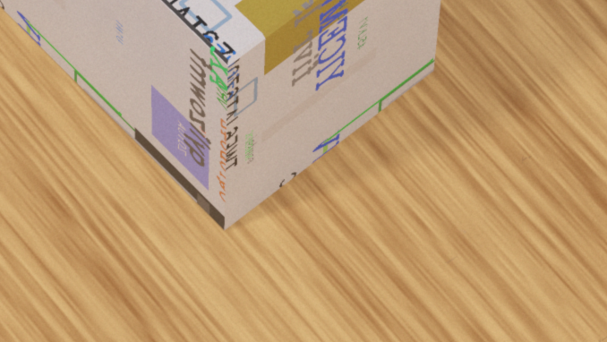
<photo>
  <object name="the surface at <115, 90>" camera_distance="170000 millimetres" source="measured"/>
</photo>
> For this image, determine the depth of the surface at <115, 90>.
About 933 millimetres, going by the photo. Is 170000 millimetres a typo?
